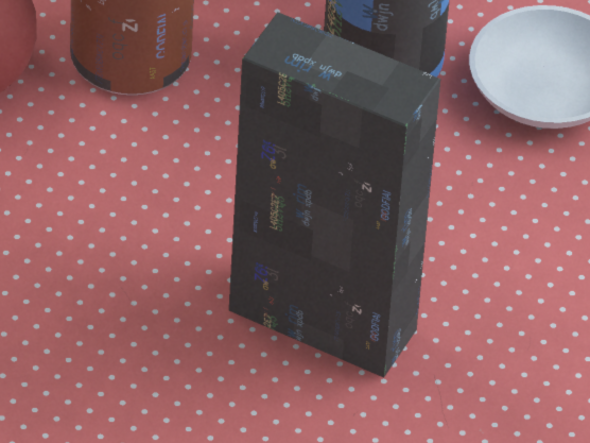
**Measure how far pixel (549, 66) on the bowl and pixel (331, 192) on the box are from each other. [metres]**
approx. 0.27 meters

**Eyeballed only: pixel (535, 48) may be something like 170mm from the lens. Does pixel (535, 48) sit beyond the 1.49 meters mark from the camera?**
yes

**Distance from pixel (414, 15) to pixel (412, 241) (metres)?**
approx. 0.18 meters

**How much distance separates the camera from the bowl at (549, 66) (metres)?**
approx. 2.73 meters

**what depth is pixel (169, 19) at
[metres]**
approx. 2.67 meters

